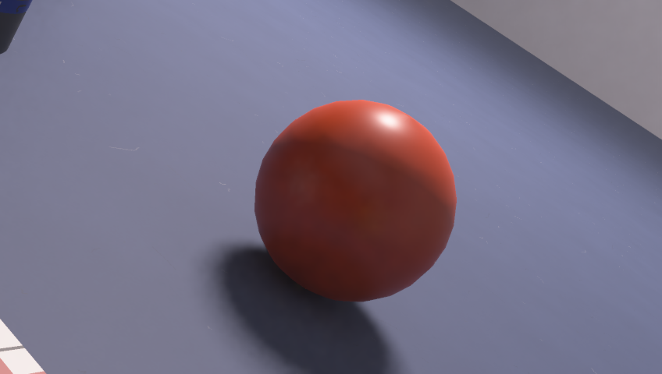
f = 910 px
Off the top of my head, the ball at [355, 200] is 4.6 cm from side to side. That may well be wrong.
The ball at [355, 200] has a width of 5.4 cm.
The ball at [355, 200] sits 22.9 cm from the camera.
